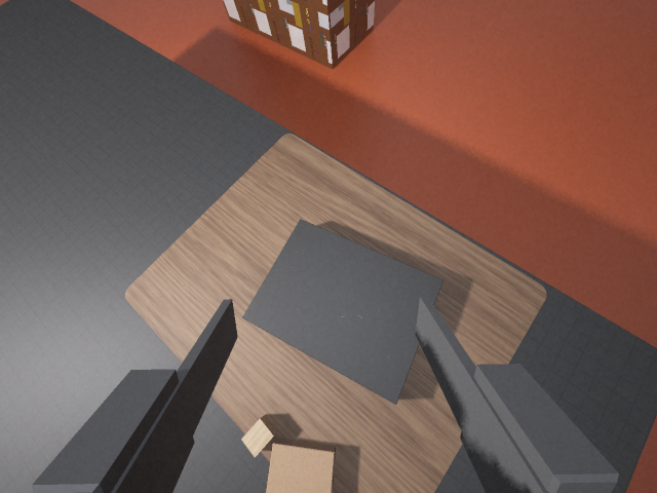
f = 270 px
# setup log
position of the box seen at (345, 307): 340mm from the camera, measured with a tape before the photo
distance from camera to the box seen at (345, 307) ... 340mm
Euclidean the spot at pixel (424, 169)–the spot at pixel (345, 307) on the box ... 928mm
